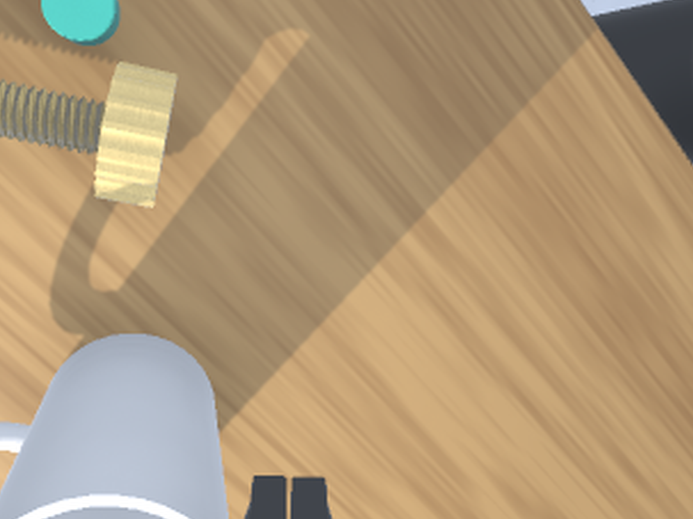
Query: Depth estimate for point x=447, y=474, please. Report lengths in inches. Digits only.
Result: 12.4
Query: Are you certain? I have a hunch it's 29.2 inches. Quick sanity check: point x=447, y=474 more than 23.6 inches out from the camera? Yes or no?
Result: No
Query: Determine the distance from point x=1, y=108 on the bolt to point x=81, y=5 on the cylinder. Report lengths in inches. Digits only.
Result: 1.8
